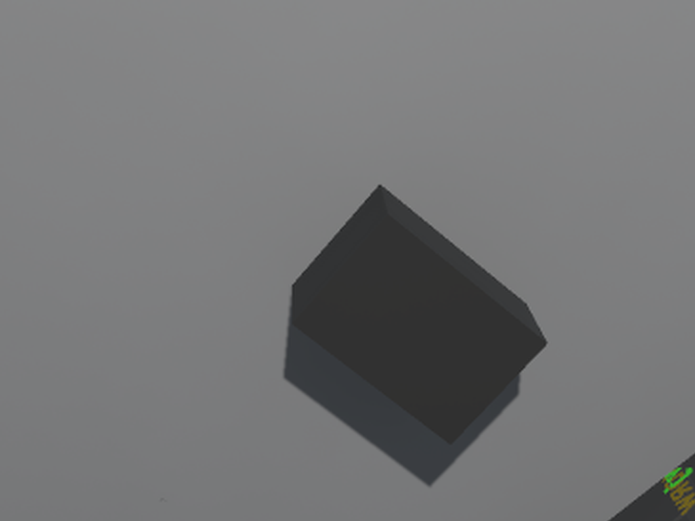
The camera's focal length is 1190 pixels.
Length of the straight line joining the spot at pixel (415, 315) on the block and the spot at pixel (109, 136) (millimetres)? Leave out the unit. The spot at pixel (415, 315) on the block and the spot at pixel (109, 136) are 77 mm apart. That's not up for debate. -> 77
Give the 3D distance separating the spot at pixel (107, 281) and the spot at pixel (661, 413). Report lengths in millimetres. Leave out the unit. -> 135
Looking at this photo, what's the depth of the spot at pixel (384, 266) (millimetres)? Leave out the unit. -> 245
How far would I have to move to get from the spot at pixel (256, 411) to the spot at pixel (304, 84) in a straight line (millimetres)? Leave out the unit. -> 78
